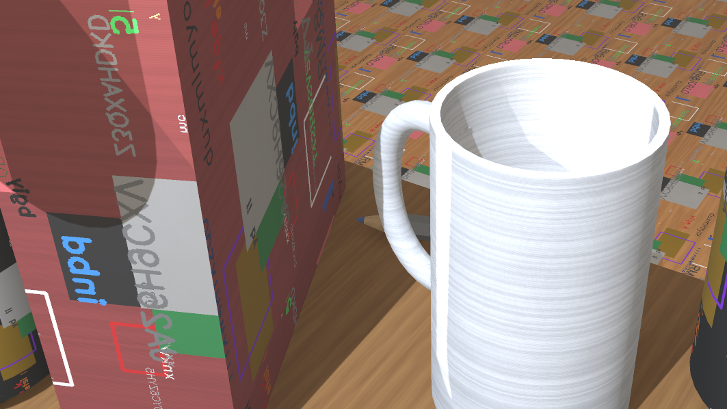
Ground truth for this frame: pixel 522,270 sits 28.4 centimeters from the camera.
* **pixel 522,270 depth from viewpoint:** 28.4 centimeters
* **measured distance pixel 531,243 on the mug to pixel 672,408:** 10.5 centimeters
